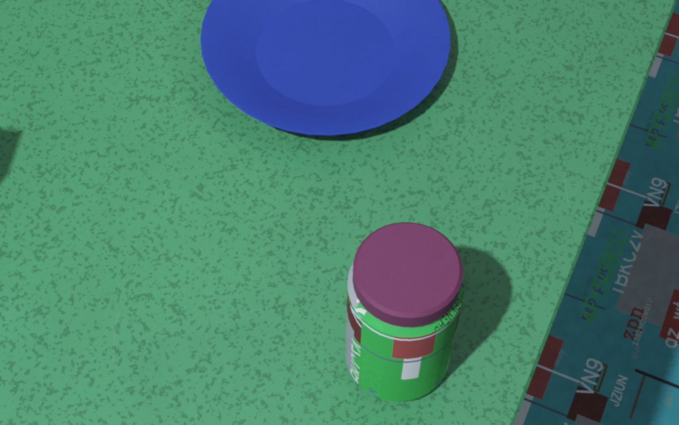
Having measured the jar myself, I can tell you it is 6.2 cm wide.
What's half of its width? 3.1 cm.
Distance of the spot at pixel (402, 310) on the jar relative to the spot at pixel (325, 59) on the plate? 28.8 cm.
